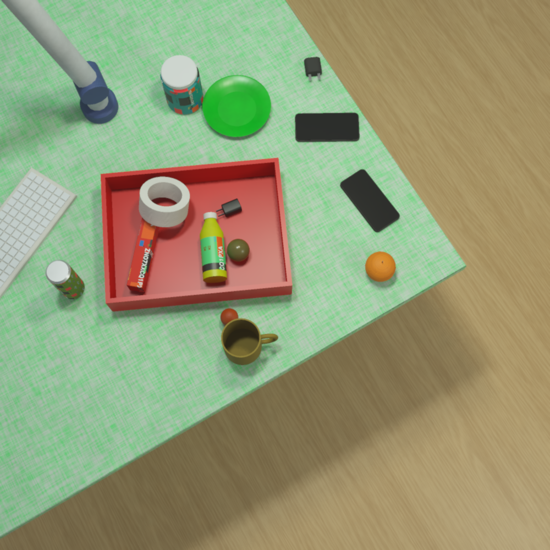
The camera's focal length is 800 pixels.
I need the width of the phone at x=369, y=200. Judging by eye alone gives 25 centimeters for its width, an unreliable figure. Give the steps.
Depth ≈ 184.1 cm
Edge pixels: (357, 209), (381, 191)
Size in pixels = sqrt((381 - 357)^2 + (209 - 191)^2) = 30 px
Real size = depth * size in pixels / focal length = 184.1 * 30 / 800 = 6.9 cm
